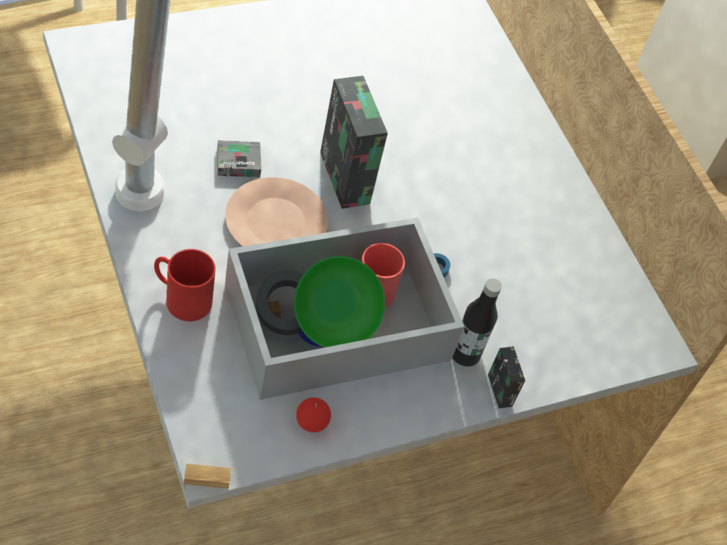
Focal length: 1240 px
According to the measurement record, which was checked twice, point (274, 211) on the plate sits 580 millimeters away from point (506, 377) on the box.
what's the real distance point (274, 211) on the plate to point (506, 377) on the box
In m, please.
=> 0.58 meters.
